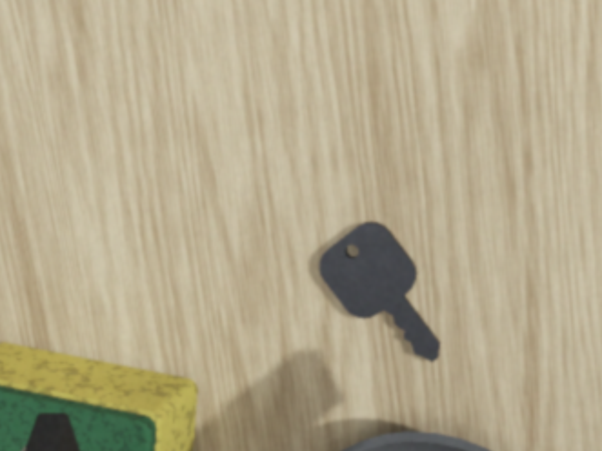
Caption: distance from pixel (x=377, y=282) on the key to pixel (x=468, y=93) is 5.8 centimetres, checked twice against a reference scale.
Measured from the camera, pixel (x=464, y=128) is 20.5 centimetres away.
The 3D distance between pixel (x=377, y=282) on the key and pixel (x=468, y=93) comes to 5.8 centimetres.
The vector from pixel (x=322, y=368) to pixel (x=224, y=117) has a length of 8.1 centimetres.
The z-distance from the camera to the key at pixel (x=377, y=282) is 21.2 centimetres.
